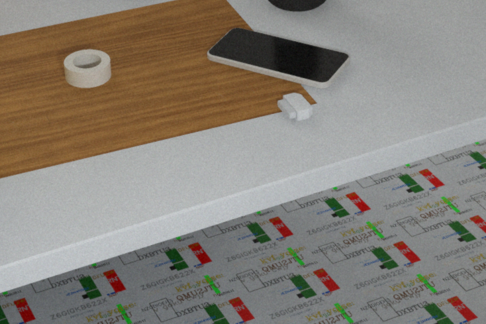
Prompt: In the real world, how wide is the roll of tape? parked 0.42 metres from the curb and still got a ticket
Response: 0.05 metres

